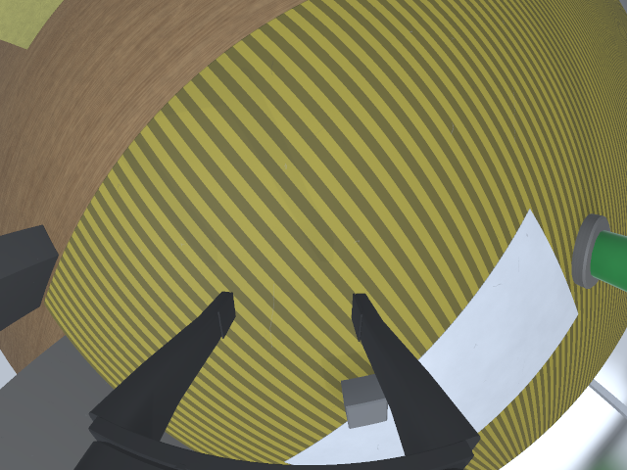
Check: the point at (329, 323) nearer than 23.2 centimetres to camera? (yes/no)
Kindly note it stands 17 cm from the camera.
yes

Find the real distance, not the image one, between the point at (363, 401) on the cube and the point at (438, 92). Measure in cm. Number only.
22.8

